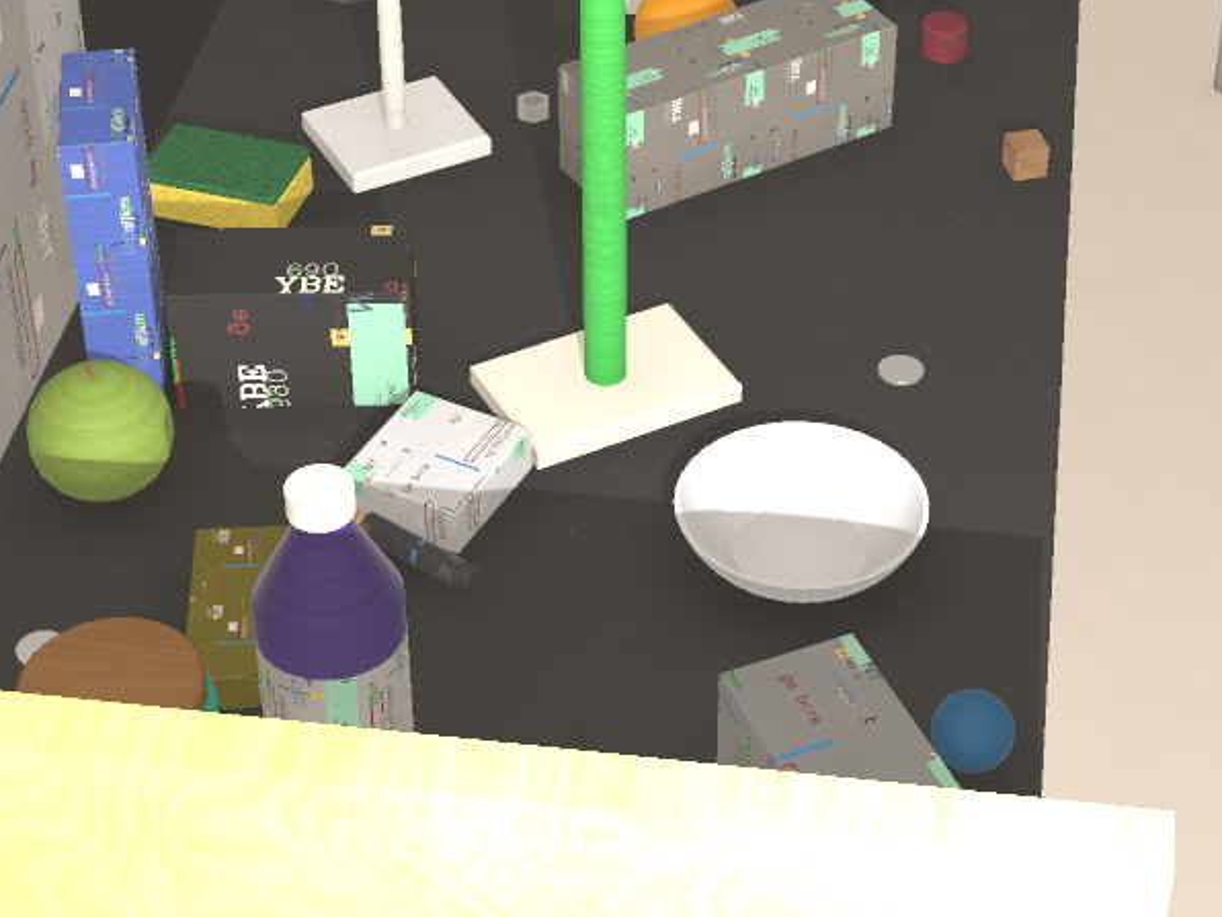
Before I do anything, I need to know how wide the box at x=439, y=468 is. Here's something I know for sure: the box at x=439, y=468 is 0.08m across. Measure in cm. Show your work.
True size = 8.0 cm (given)
No estimate is needed, so the answer is 8.0 cm.
